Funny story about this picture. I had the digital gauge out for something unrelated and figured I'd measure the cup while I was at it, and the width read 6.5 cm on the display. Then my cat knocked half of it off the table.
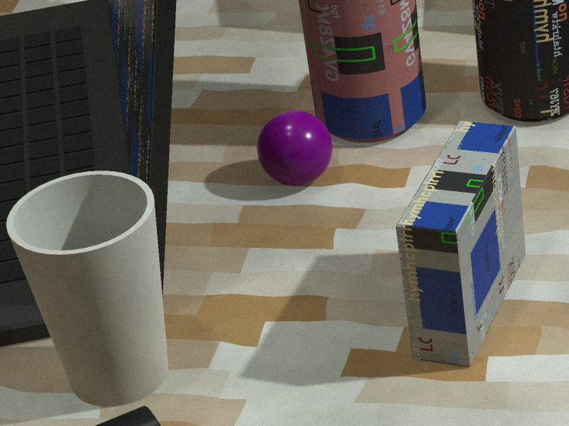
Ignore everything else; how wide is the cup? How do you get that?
Real span = 6.5 cm (as stated)
There's nothing to calculate: the width is 6.5 cm.
